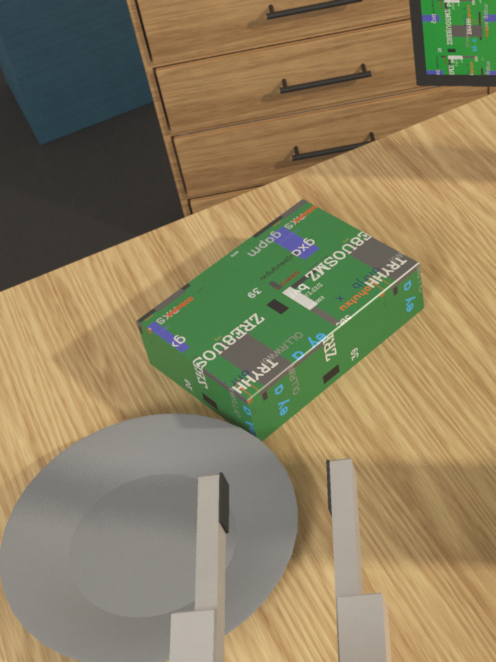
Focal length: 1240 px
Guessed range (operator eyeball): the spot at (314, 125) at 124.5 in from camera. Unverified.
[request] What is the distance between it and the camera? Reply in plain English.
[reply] Relative to the camera, the spot at (314, 125) sits at a depth of 89 in.
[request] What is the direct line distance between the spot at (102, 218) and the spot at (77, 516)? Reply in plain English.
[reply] The Euclidean distance from the spot at (102, 218) to the spot at (77, 516) measures 70.4 in.
